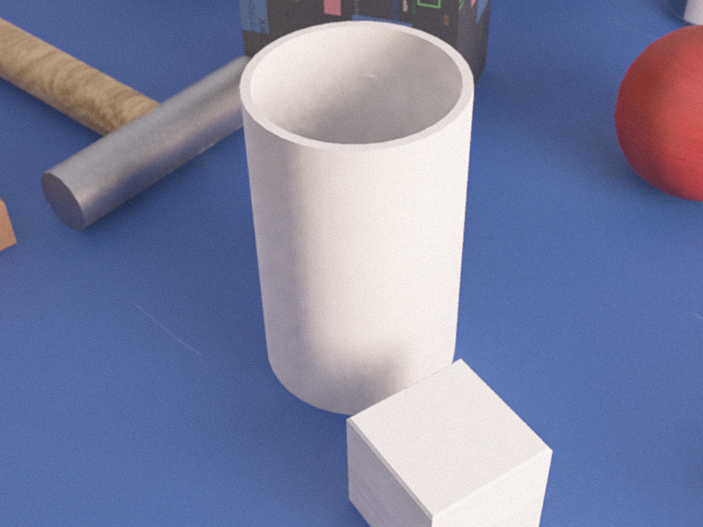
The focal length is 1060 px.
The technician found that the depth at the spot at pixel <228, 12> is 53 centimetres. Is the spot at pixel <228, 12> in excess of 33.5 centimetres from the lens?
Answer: yes
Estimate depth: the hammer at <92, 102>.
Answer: 43.8 centimetres
